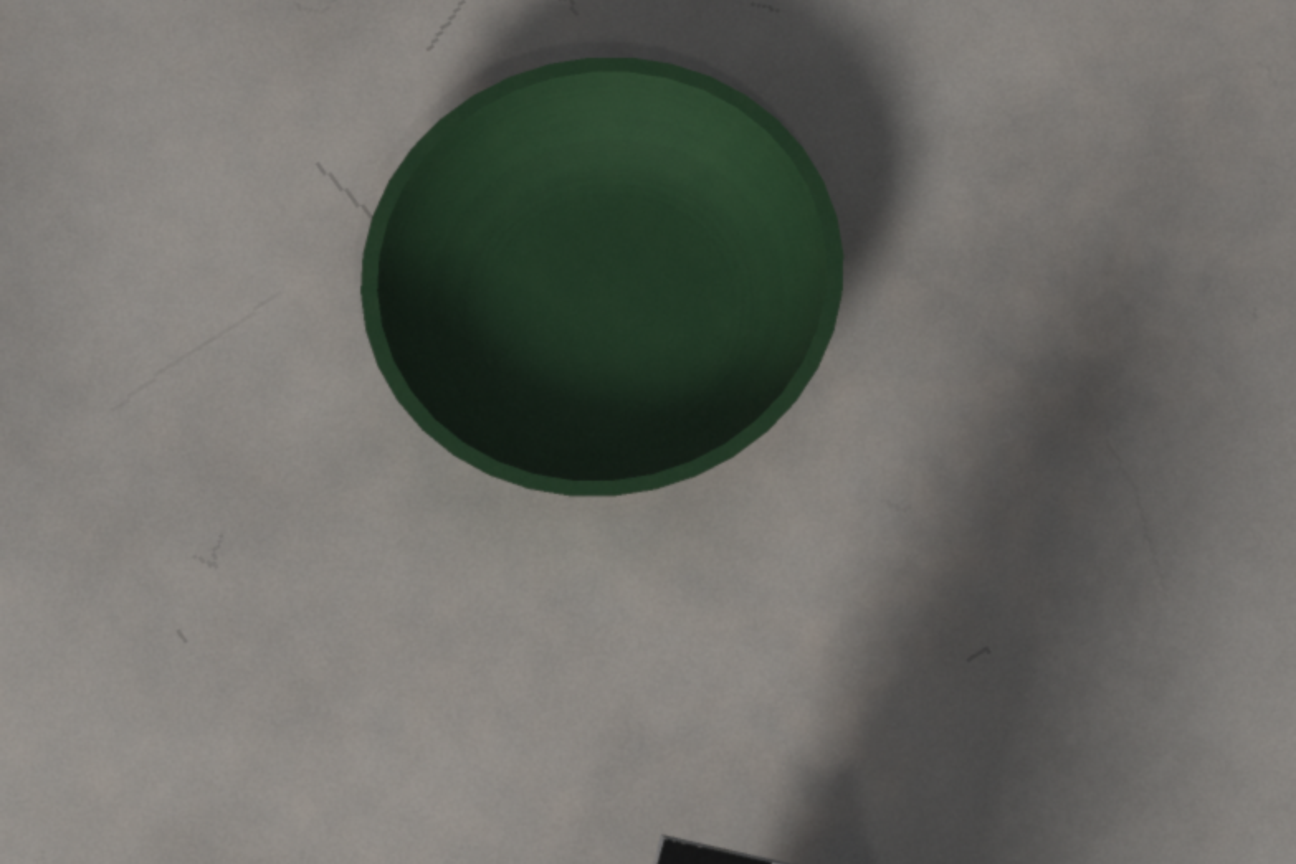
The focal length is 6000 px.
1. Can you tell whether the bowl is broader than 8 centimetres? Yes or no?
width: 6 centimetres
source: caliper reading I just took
No.
